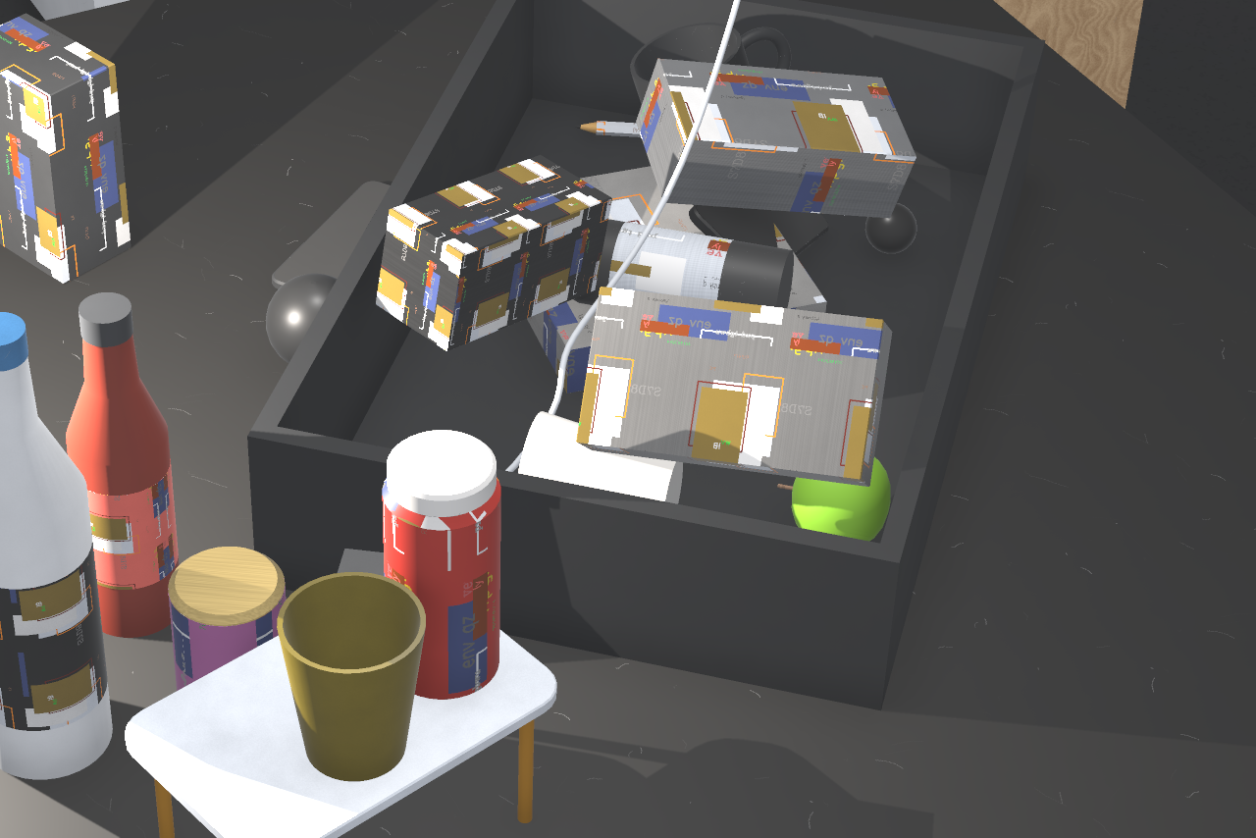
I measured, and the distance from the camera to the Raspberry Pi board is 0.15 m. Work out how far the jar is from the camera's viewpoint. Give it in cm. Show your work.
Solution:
Actual size ≈ 6.2 cm
Opposite edges: (384, 564), (499, 564)
Size in the image = 499 − 384 = 115 px
Focal length ≈ 2940 px
Depth = focal length × actual size / size in the image = 2940 × 6.2 / 115 = 158.5 cm
